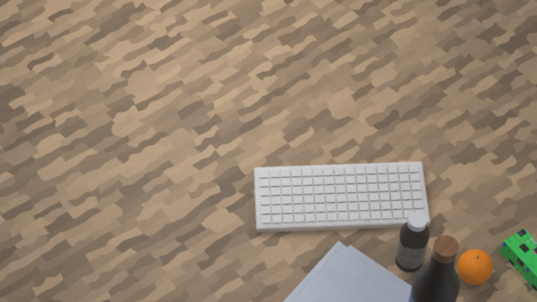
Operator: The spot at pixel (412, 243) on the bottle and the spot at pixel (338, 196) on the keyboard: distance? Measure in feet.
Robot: Approx. 0.6 feet.
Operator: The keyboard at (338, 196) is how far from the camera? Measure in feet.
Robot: Approx. 6.3 feet.
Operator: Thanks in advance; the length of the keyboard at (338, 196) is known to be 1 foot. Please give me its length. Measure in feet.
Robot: 1 foot.
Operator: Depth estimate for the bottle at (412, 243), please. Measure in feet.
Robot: Approx. 6 feet.
